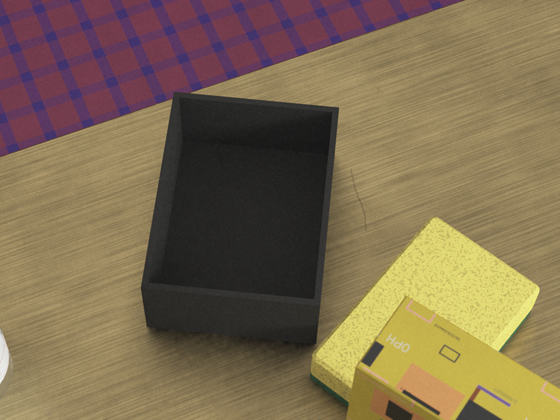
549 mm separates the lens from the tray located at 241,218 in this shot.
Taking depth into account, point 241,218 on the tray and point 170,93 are 864 mm apart.
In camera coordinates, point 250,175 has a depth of 559 mm.
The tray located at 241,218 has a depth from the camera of 549 mm.
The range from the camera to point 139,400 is 512 mm.
